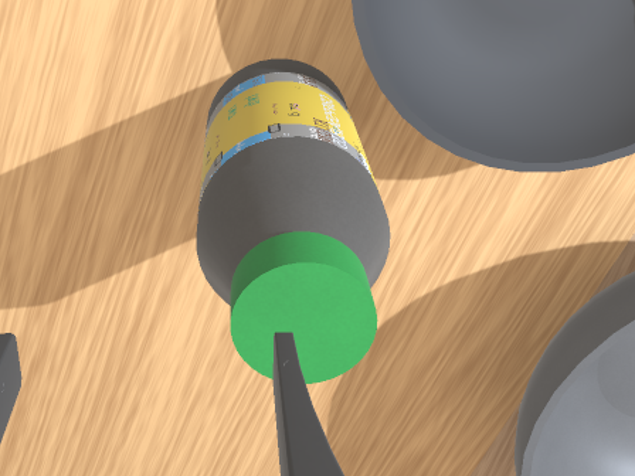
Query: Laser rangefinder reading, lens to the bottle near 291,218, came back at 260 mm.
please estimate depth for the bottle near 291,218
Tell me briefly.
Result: 260 mm from the camera.
